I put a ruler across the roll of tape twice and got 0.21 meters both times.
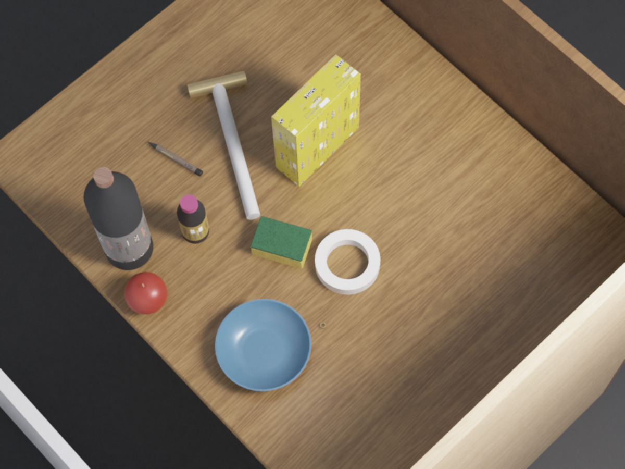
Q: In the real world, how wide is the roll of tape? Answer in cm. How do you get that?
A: Actual span = 21.0 cm (your figure)
There's nothing to calculate: the width is 21.0 cm.
